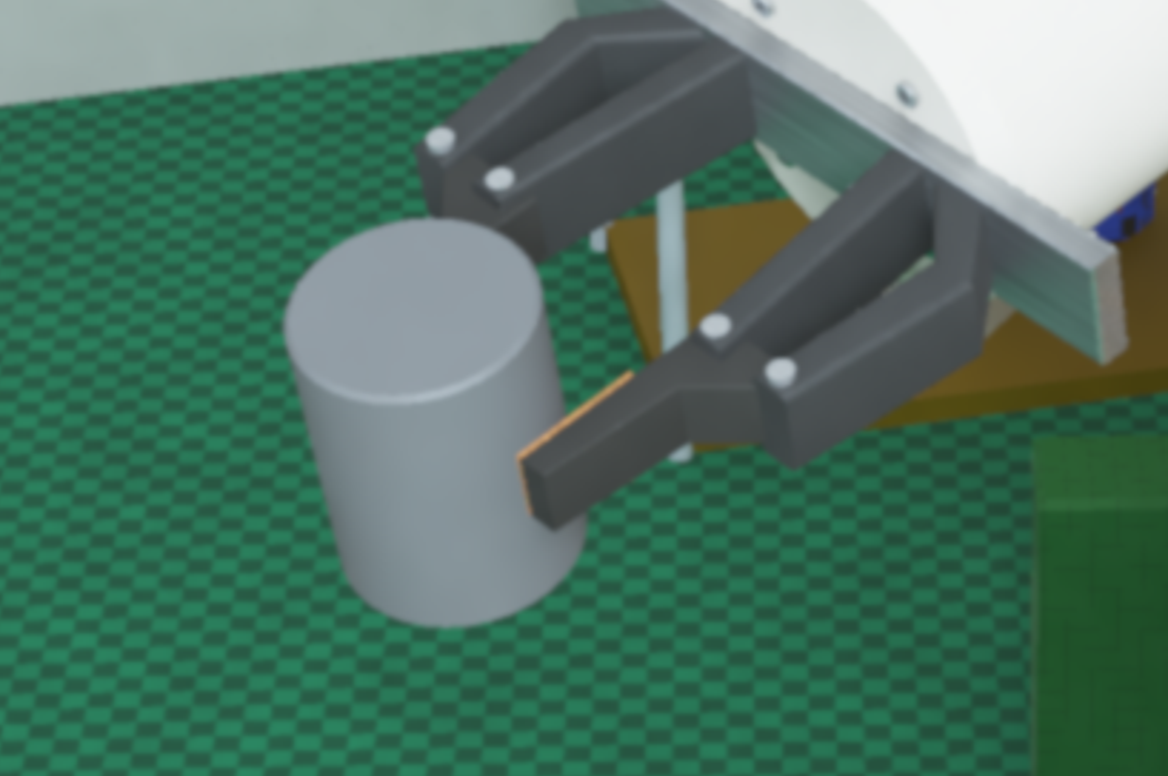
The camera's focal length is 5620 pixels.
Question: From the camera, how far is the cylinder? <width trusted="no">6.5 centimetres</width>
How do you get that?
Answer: Real size ≈ 3.9 cm
Opposite edges: (316, 453), (560, 392)
Apparent size = sqrt((560 - 316)^2 + (453 - 392)^2) = 252 px
Distance from the camera = focal length * real size / apparent size = 5620 * 3.9 / 252 = 87.0 cm
